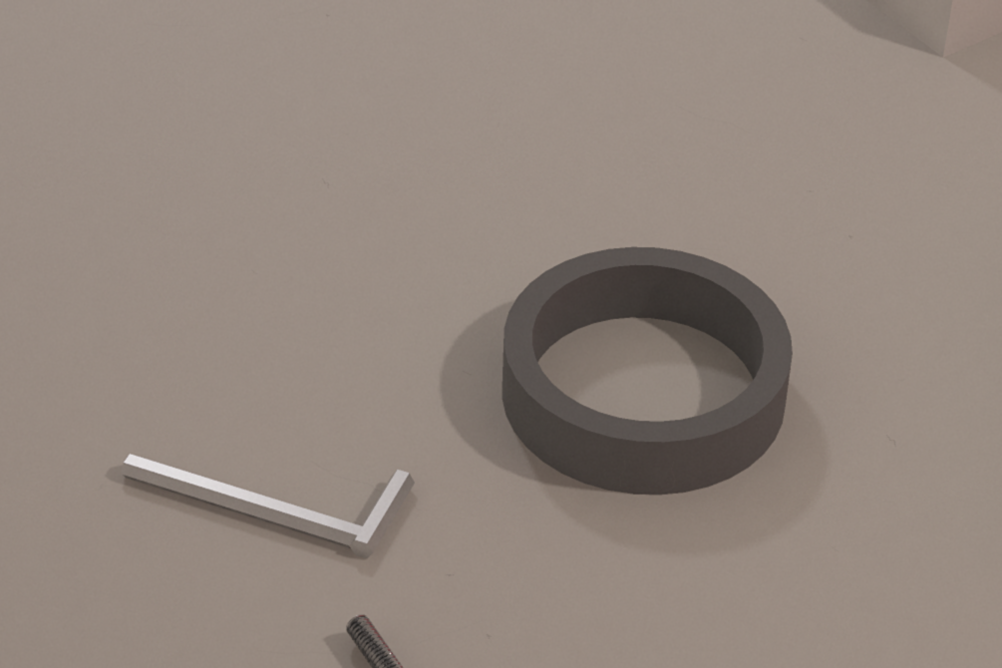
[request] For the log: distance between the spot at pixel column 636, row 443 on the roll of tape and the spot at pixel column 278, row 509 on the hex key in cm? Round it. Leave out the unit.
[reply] 12
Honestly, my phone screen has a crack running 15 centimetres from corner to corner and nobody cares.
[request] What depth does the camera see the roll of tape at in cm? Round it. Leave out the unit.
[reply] 88
